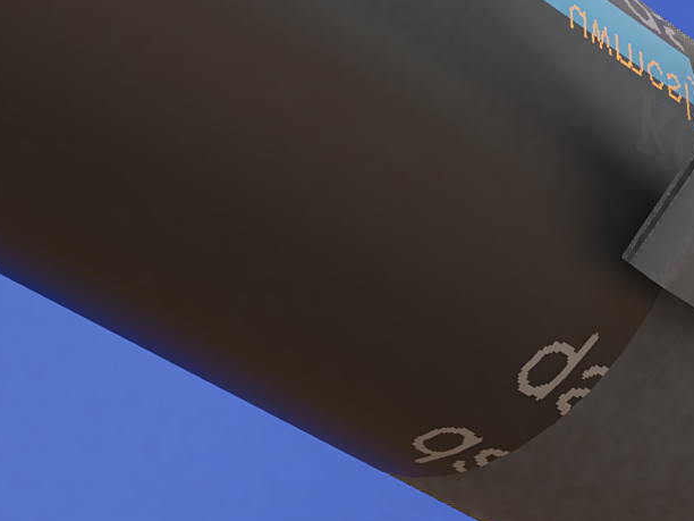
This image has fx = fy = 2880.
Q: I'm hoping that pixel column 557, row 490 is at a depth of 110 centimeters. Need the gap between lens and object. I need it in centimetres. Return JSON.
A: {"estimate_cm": 39.4}
